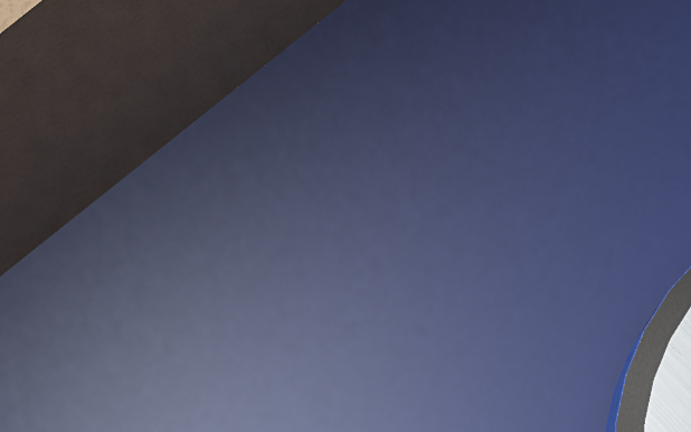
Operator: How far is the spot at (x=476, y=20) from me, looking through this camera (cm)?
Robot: 46.7
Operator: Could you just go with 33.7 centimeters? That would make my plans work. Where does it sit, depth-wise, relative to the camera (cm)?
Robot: 46.7
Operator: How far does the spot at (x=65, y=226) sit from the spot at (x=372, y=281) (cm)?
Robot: 5.3
